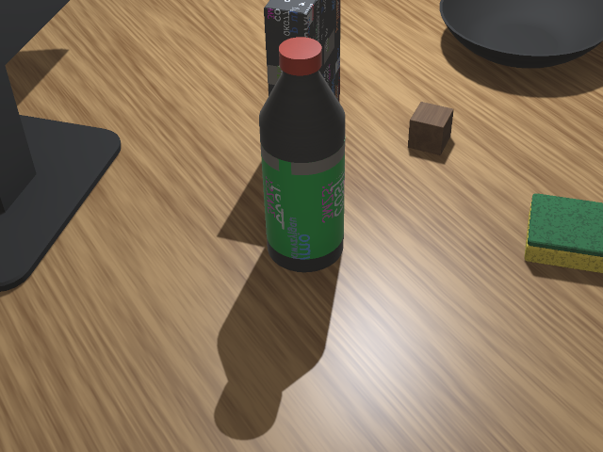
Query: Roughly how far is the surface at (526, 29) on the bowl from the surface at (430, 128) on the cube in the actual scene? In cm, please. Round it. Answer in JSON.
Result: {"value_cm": 26}
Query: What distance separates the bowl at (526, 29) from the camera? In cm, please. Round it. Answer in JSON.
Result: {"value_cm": 99}
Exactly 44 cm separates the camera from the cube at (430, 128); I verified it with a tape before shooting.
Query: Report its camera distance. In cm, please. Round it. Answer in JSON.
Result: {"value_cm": 44}
